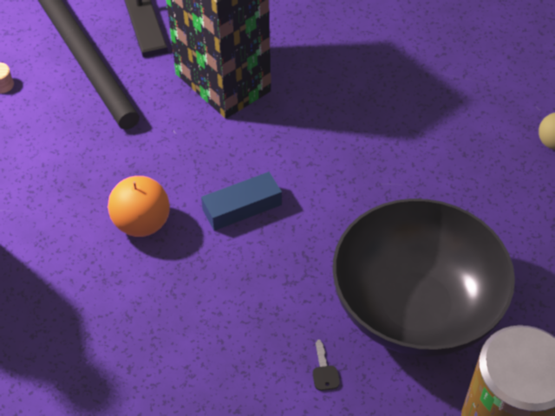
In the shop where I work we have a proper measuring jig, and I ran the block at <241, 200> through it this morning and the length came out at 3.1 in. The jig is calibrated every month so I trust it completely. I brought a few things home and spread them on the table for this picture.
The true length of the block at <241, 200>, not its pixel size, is 3.1 in.
